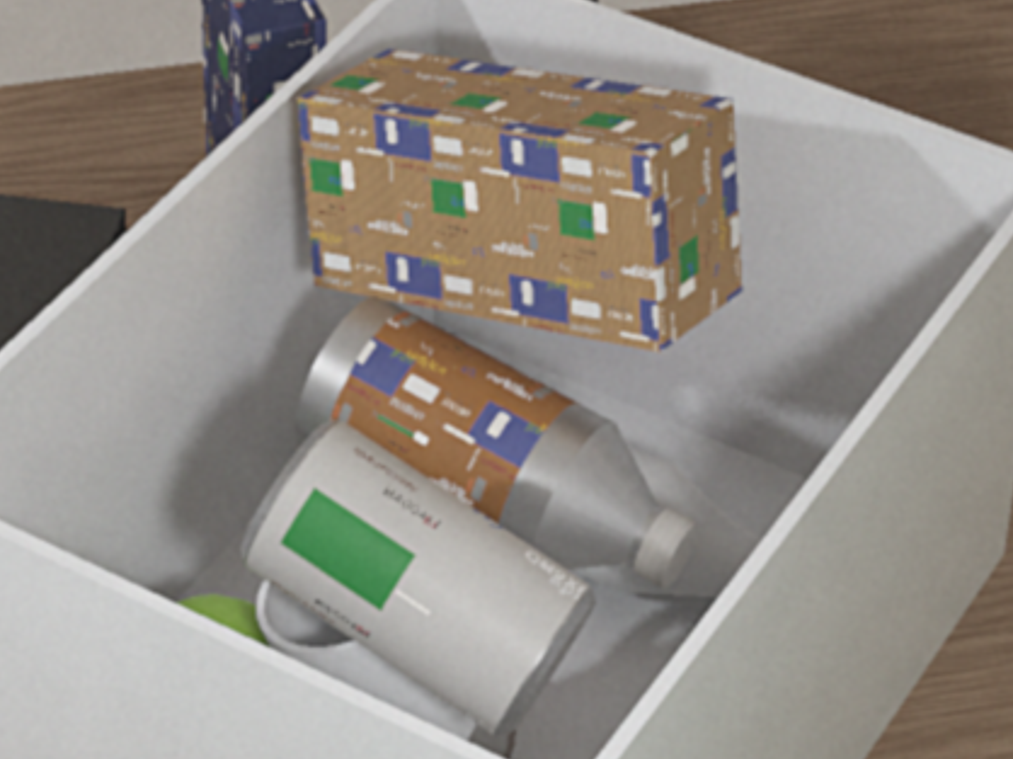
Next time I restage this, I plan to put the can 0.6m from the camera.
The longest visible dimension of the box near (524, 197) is 0.2m.
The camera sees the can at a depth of 1.3m.
